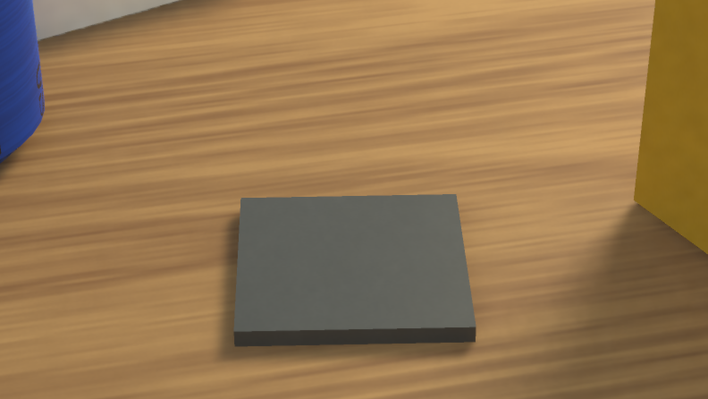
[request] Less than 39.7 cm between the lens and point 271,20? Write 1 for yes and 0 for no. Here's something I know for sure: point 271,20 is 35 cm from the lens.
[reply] 1
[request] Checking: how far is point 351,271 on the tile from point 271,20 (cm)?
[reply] 9.8 cm
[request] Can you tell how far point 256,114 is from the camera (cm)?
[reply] 31.7 cm
